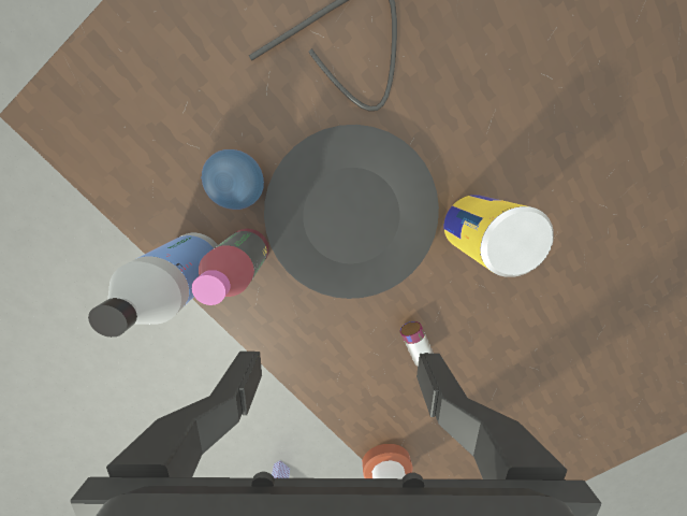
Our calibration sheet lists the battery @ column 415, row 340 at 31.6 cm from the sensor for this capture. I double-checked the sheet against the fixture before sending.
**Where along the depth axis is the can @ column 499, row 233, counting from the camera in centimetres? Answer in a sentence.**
The camera is 21.8 centimetres from the can @ column 499, row 233.

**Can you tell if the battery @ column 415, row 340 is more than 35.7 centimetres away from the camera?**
nope

